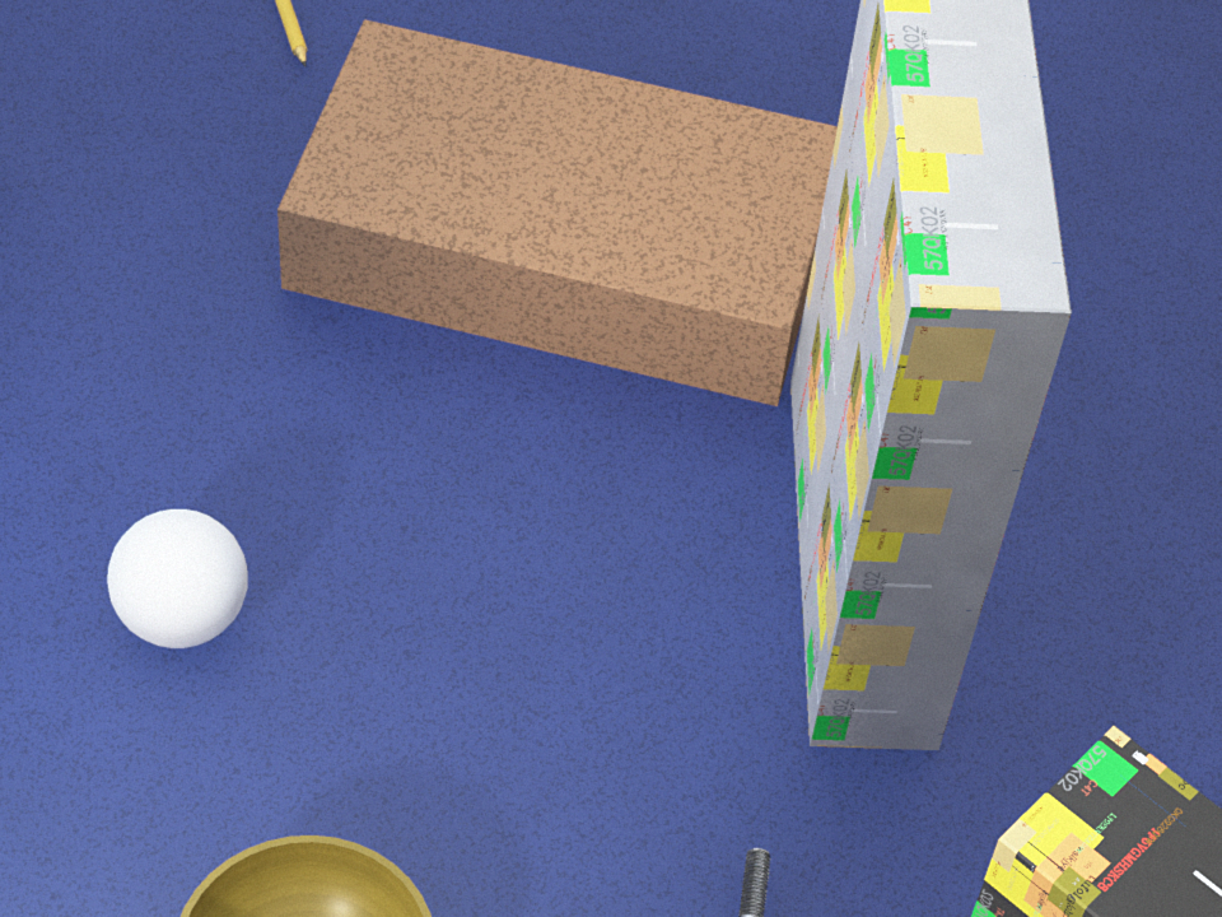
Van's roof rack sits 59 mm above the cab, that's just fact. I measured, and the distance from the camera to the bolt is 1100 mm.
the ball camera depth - 1128 mm
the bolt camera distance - 1100 mm
